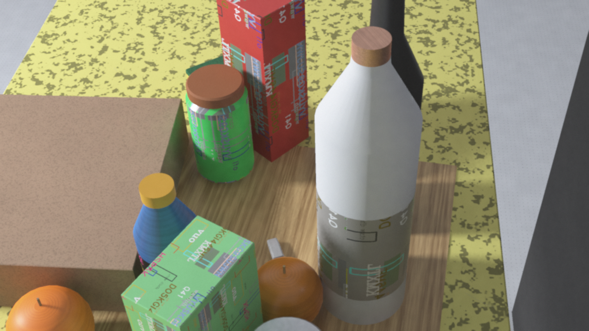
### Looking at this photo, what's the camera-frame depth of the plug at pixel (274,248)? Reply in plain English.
Estimated at 32.9 inches.

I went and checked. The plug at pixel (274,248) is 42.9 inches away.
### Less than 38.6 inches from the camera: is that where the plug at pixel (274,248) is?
no

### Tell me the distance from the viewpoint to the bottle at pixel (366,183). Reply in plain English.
The camera is 32.5 inches from the bottle at pixel (366,183).

